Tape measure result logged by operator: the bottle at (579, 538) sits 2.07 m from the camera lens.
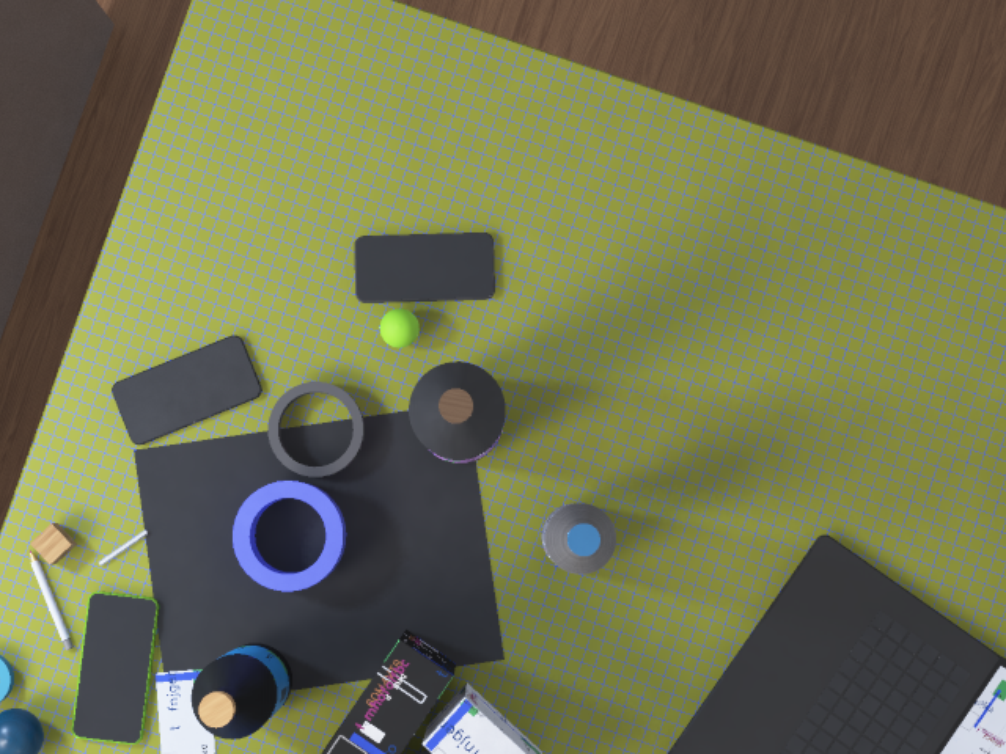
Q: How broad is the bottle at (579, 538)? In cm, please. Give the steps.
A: Depth ~ 207.0 cm (your figure)
Endpoints: (553, 511), (605, 563)
Apparent span = sqrt((605 - 553)**2 + (563 - 511)**2) = 74 px
Focal length ~ 2060 px
Real span = depth * apparent span / focal length = 207.0 * 74 / 2060 = 7.4 cm
